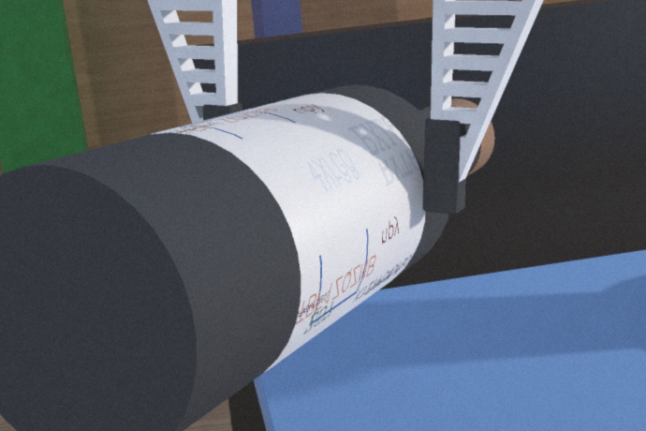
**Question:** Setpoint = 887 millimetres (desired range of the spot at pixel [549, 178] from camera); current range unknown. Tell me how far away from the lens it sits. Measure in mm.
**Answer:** 997 millimetres.

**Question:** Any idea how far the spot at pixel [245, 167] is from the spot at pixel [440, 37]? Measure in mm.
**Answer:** 78 millimetres.

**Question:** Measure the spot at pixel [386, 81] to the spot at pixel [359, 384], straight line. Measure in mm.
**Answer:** 362 millimetres.

